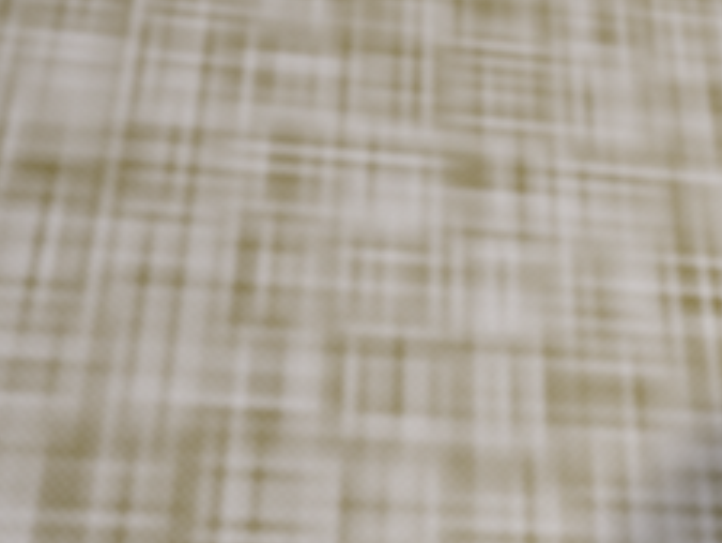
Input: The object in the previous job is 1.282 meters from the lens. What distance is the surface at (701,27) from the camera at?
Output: ~0.313 meters.
